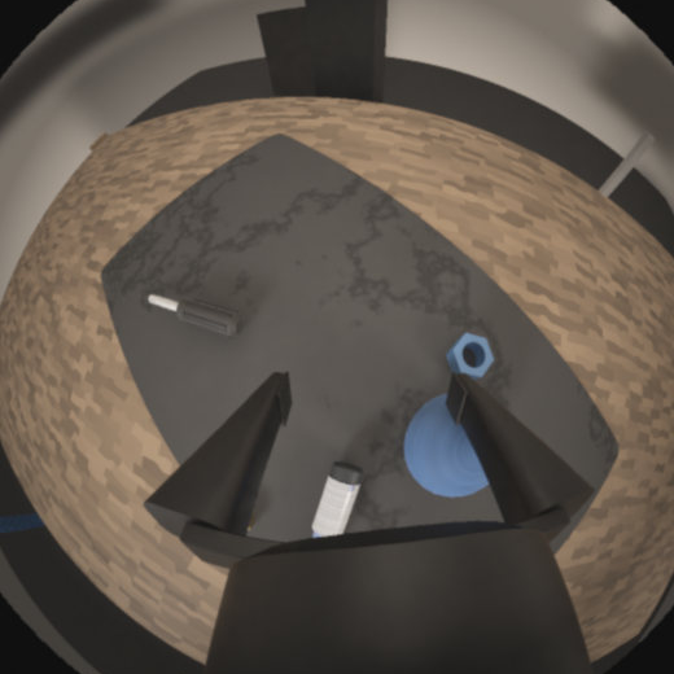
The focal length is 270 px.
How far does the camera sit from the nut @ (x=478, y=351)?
158 millimeters

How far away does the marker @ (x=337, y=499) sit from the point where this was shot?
127 millimeters

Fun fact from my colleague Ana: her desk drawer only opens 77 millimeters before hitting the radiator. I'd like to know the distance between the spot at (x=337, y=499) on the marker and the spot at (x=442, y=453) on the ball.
65 millimeters

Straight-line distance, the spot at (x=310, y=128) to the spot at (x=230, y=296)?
233 millimeters

